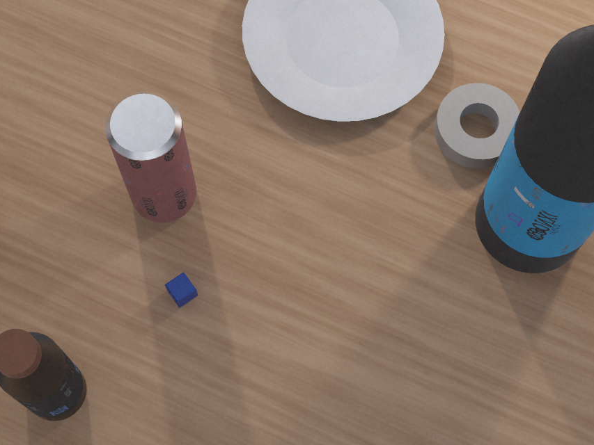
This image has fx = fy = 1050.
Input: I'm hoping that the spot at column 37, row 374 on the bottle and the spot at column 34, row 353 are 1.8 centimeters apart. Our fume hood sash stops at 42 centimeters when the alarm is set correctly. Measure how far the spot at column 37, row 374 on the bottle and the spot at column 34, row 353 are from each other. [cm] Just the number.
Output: 2.3
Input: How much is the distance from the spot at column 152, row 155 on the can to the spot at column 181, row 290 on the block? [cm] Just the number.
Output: 13.1
